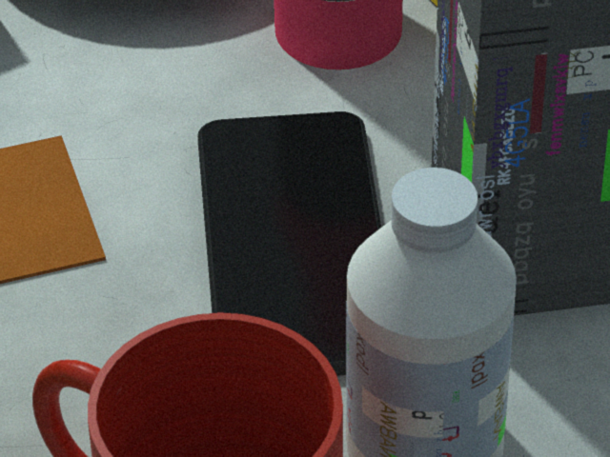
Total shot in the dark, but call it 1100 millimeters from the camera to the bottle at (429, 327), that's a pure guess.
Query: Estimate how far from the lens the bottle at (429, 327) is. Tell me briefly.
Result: The depth of the bottle at (429, 327) is 806 millimeters.
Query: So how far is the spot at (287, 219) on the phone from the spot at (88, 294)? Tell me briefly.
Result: Straight-line distance, the spot at (287, 219) on the phone to the spot at (88, 294): 91 millimeters.
